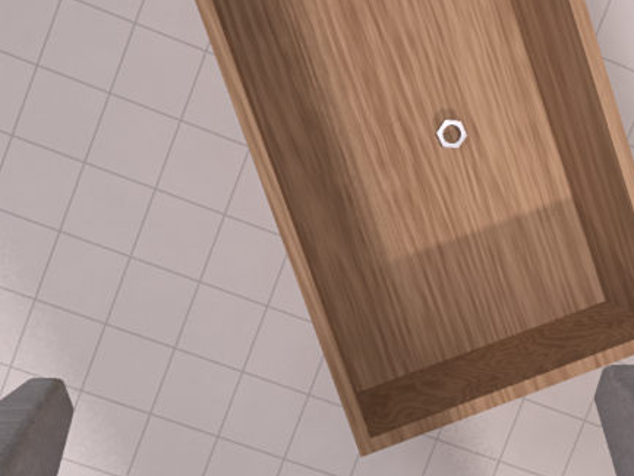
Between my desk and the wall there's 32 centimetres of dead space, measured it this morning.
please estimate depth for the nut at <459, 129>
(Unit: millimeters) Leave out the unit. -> 260
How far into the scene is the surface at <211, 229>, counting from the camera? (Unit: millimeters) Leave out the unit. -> 267
